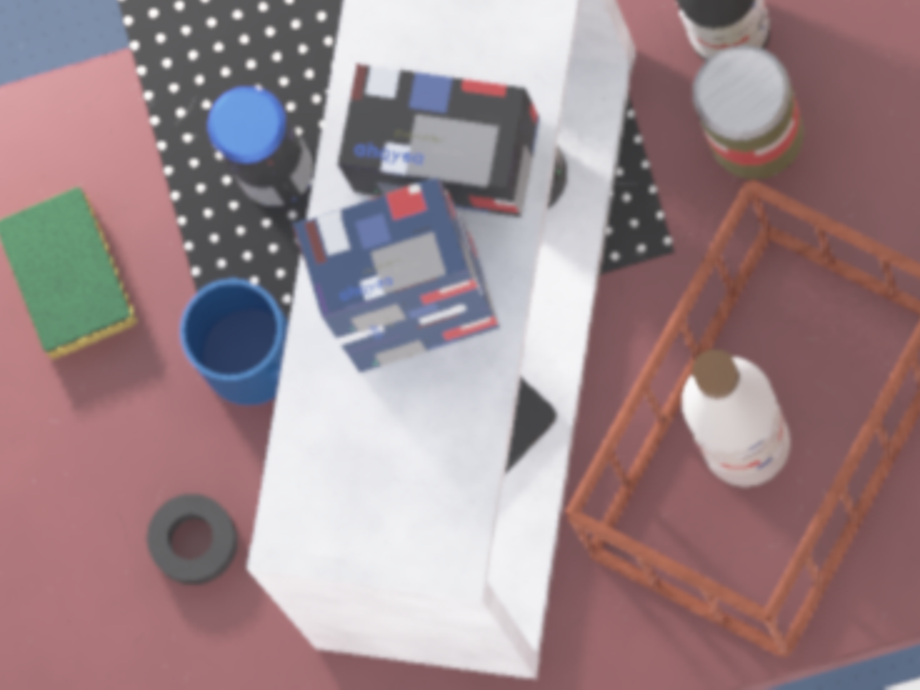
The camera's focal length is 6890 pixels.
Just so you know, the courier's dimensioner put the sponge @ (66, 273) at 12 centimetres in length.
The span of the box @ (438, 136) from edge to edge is 8 centimetres.
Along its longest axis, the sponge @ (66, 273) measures 12 centimetres.
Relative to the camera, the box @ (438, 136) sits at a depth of 503 centimetres.
